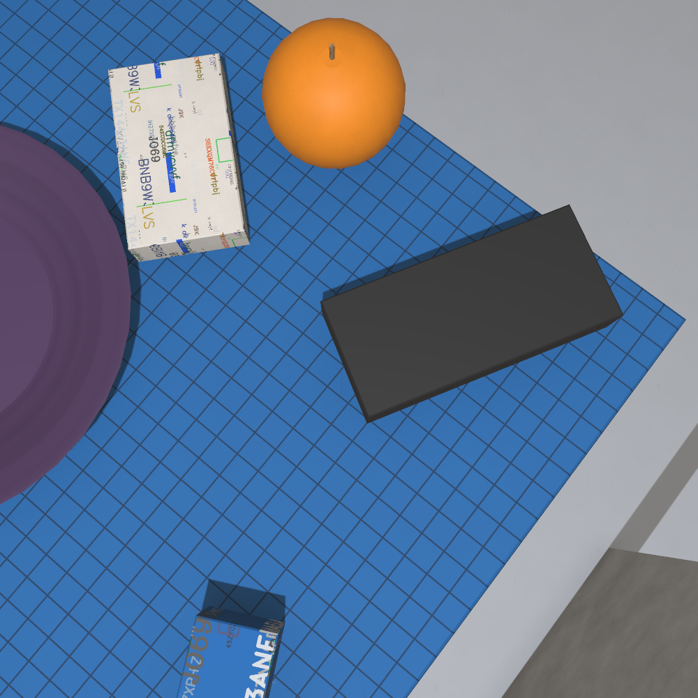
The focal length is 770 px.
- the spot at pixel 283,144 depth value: 0.41 m.
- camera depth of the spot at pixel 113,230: 0.412 m.
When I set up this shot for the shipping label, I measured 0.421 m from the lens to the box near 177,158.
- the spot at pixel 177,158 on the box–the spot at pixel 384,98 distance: 0.119 m.
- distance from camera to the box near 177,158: 0.421 m.
